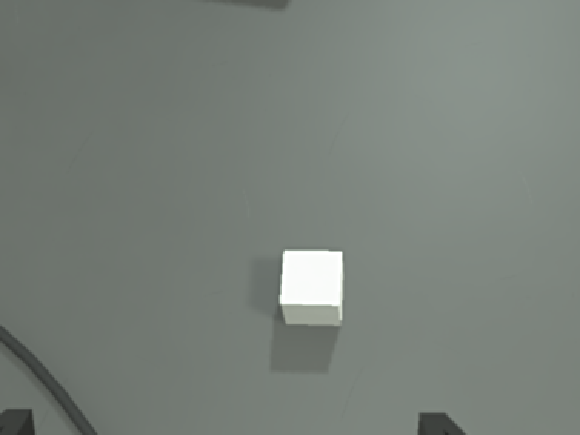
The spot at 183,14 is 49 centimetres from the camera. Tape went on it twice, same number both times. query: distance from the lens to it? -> It's 49 centimetres away.
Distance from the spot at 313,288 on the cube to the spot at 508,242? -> Straight line: 10.5 centimetres.
